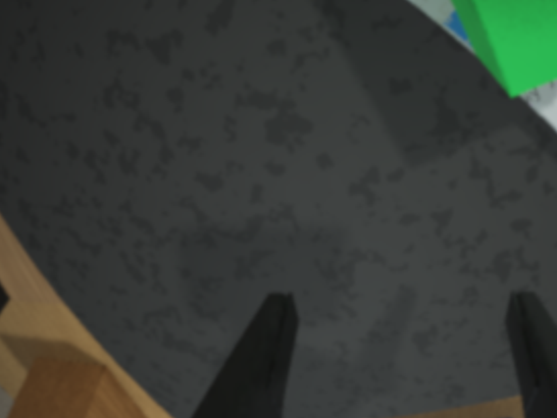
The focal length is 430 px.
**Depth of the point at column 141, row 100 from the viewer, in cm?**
15.8

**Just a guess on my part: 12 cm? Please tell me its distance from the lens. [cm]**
15.8

